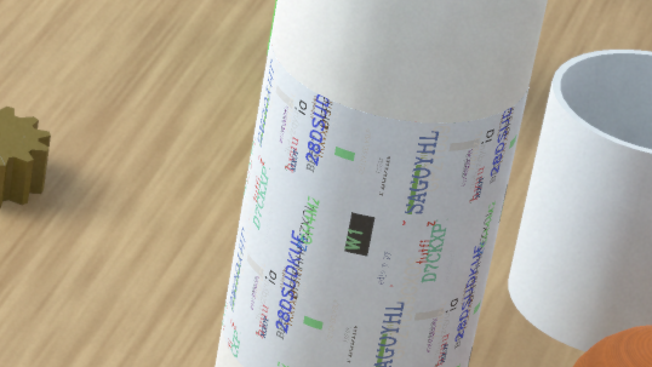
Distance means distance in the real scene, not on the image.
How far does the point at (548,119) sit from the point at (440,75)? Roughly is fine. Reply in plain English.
Close to 19 cm.

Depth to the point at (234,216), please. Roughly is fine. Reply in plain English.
The camera is 124 cm from the point at (234,216).

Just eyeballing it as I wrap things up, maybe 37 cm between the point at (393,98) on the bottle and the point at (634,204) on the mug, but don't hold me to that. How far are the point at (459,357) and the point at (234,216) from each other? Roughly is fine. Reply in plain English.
roughly 19 cm

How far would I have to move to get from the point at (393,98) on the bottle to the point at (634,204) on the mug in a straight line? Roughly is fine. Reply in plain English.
I'd say 19 cm.

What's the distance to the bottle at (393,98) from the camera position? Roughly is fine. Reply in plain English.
I'd say 100 cm.

